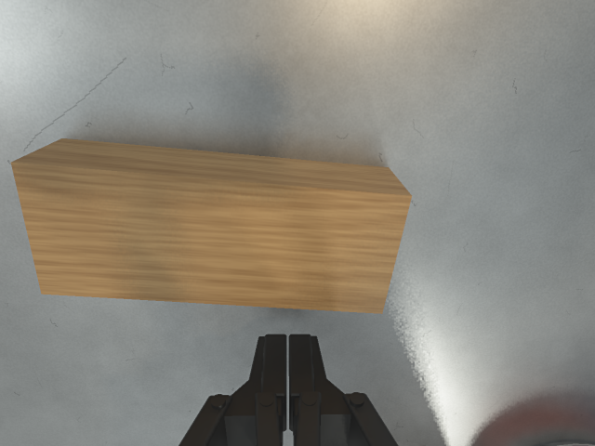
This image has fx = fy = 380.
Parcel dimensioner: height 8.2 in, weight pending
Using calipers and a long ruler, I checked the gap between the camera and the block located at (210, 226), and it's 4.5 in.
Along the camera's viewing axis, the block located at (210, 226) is 4.5 in out.
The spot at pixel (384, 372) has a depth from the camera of 7.2 in.
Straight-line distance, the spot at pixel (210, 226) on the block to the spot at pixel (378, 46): 3 in.
